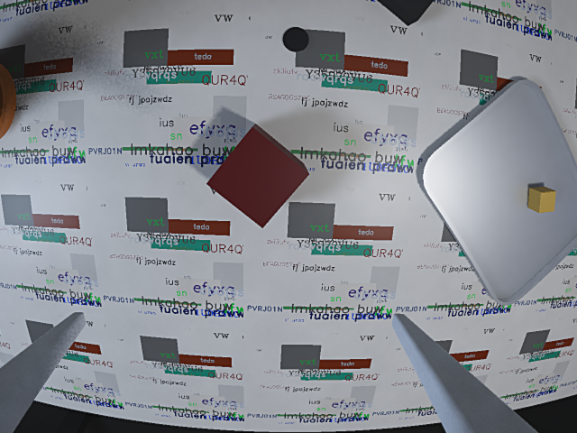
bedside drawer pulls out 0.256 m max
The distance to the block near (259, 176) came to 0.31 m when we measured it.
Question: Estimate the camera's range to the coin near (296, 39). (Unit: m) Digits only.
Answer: 0.333

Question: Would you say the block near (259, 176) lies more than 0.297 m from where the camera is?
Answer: Yes

